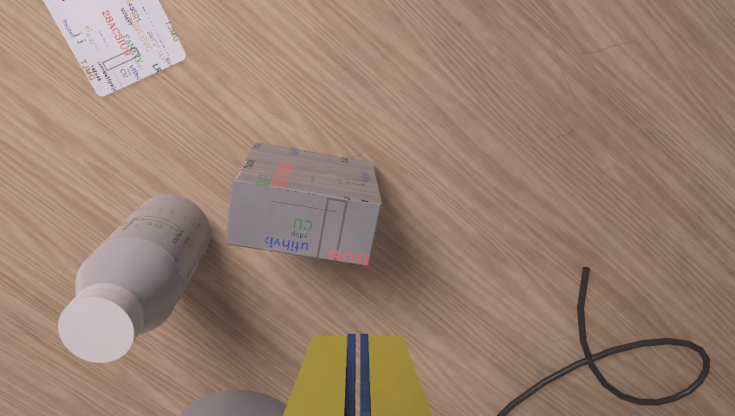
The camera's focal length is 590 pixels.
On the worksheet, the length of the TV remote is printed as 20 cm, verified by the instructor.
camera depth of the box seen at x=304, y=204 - 26.6 cm
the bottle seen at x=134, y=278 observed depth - 25.6 cm
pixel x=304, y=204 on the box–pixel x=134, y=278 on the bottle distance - 8 cm
